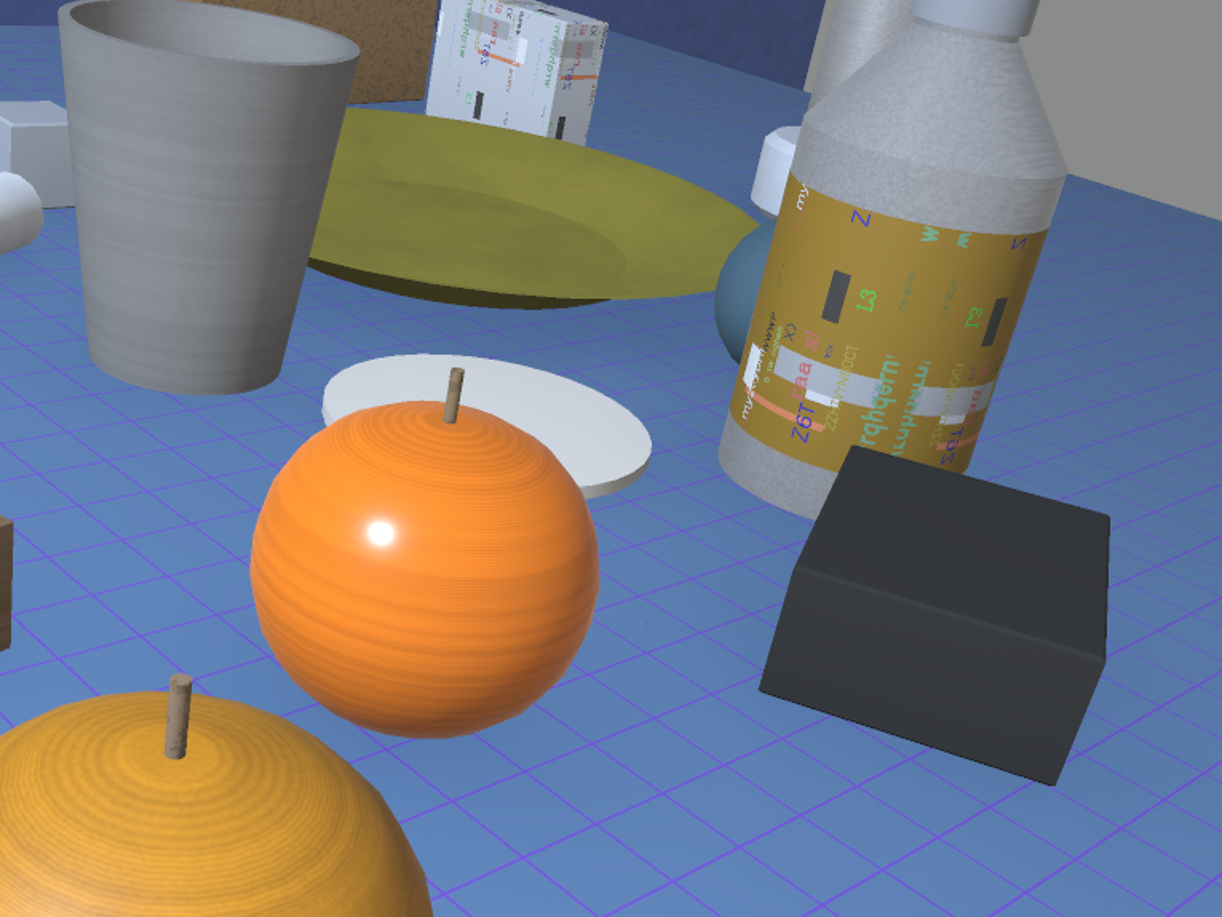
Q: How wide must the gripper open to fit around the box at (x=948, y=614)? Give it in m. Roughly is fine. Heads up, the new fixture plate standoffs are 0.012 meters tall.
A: around 0.06 meters
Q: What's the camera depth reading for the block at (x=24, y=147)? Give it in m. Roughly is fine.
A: around 0.56 meters
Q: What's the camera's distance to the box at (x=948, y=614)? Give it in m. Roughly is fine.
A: around 0.32 meters
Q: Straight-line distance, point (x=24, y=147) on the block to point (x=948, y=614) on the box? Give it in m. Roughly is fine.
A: around 0.38 meters
